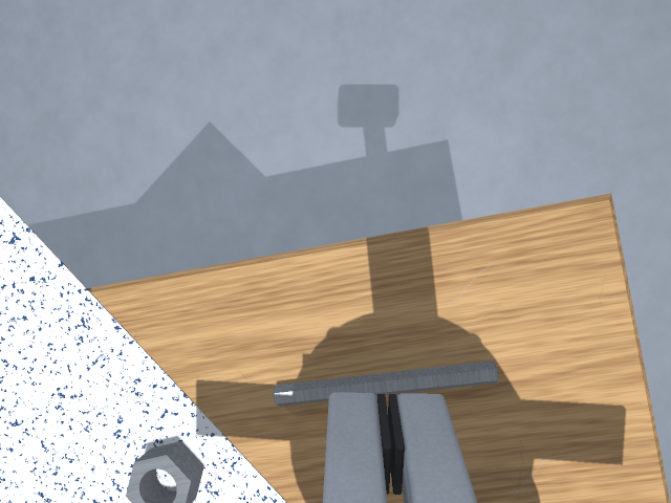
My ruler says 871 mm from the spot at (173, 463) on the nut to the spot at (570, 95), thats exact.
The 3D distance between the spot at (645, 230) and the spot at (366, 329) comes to 827 mm.
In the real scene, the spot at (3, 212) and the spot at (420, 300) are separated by 147 mm, point to point.
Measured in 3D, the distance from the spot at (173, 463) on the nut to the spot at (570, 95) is 871 mm.
